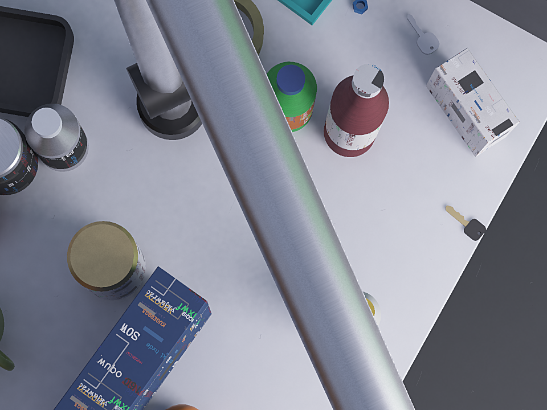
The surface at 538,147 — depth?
212.6 centimeters
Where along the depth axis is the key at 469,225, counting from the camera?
143.8 centimeters
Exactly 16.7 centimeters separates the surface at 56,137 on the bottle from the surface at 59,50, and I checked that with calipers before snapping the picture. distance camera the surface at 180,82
133.3 centimeters
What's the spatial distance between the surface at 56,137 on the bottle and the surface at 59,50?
16.7 centimeters
